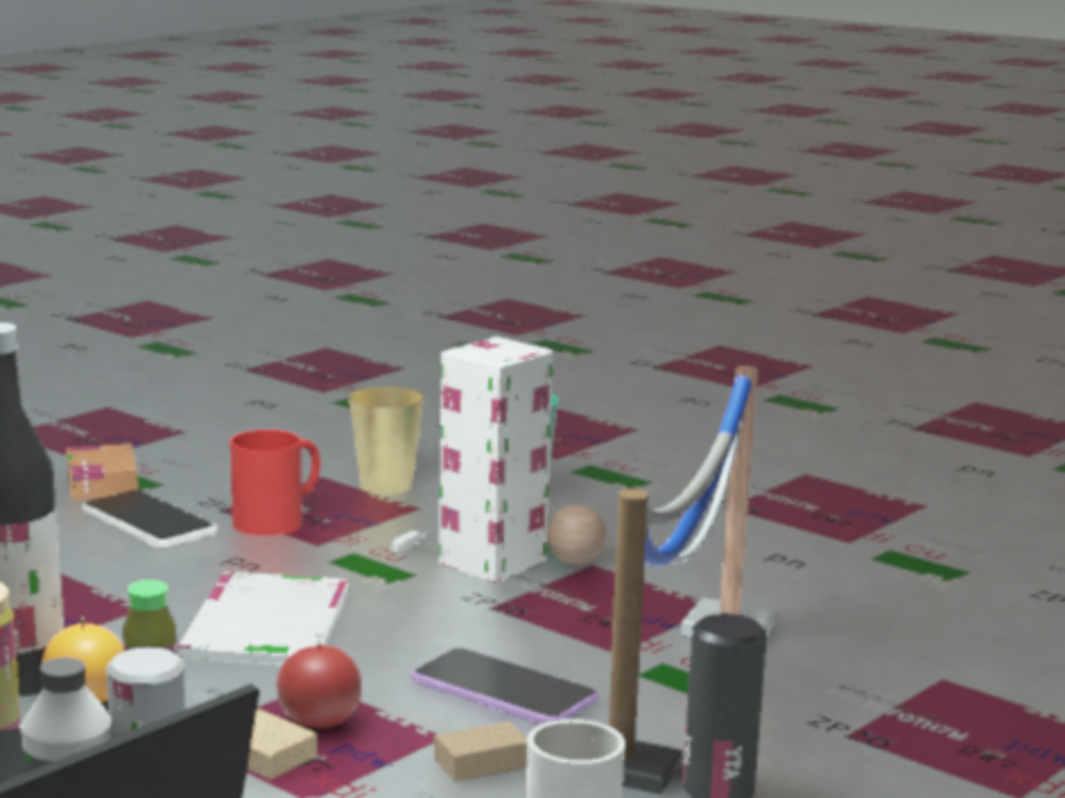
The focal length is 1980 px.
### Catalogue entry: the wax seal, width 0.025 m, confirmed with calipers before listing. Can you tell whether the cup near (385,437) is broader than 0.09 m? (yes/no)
No.

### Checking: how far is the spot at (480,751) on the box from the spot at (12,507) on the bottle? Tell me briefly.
Straight line: 0.42 m.

